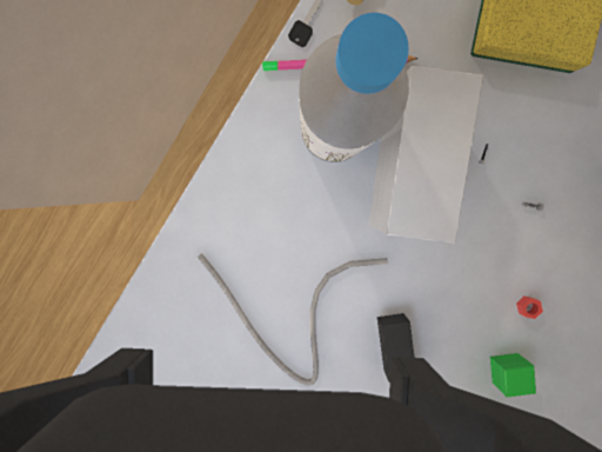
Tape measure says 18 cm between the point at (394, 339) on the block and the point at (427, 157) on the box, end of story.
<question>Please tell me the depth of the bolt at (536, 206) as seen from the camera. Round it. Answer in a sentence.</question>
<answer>The camera is 36 cm from the bolt at (536, 206).</answer>
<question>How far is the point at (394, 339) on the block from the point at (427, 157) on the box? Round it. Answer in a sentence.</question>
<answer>You said it's 18 cm.</answer>
